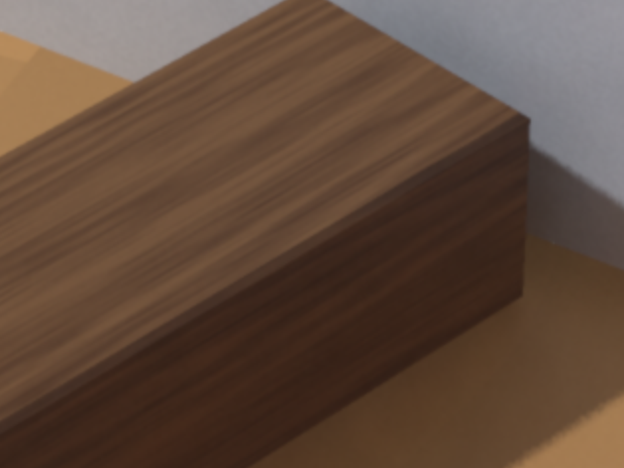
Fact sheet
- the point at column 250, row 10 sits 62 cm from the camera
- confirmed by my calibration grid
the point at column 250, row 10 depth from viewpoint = 62 cm.
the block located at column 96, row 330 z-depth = 54.9 cm.
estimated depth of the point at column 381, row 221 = 57.1 cm.
